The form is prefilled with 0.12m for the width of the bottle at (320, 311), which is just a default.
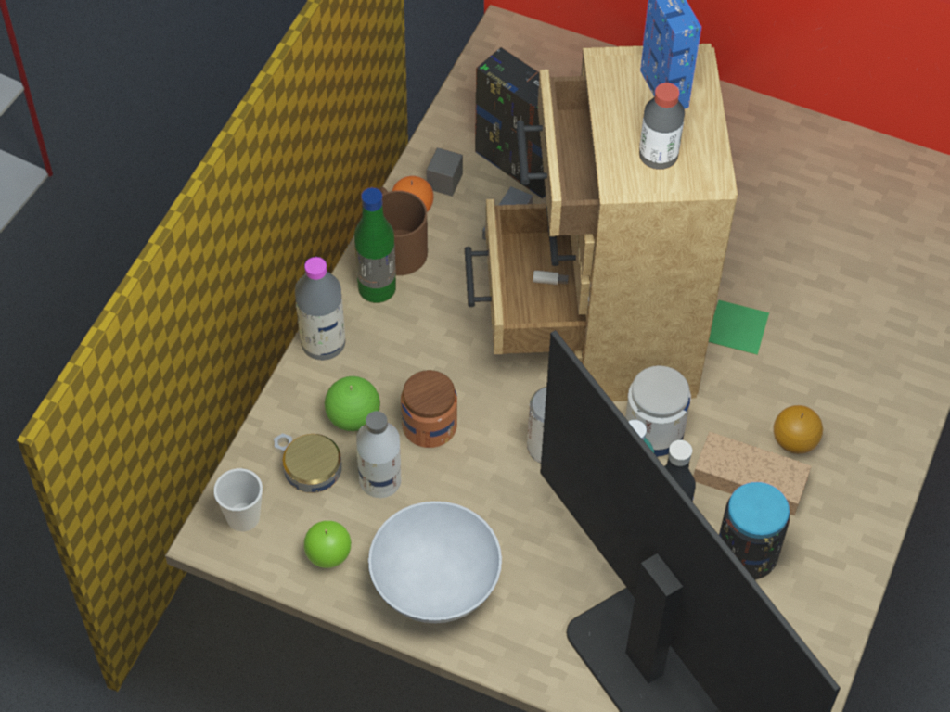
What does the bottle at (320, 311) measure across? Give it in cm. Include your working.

Depth ~ 286.4 cm
Opposite edges: (296, 311), (342, 306)
Apparent size = sqrt((342 - 296)**2 + (311 - 306)**2) = 46 px
Focal length ~ 1950 px
Real size = depth * apparent size / focal length = 286.4 * 46 / 1950 = 6.8 cm
